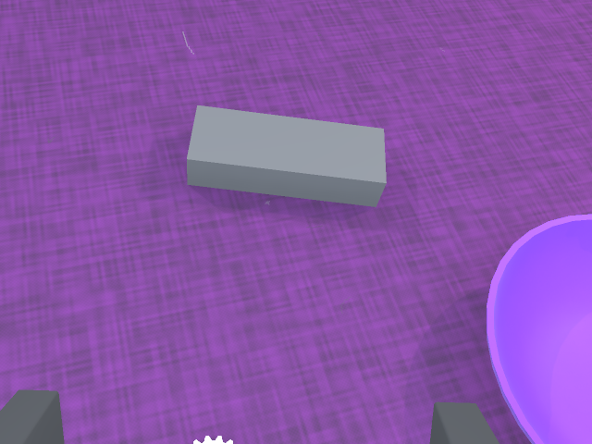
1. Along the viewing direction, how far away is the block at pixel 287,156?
roughly 294 millimetres
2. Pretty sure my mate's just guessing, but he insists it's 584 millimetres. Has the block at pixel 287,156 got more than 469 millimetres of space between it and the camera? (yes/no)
no
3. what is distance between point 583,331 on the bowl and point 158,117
roughly 243 millimetres
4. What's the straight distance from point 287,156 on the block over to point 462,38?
roughly 181 millimetres
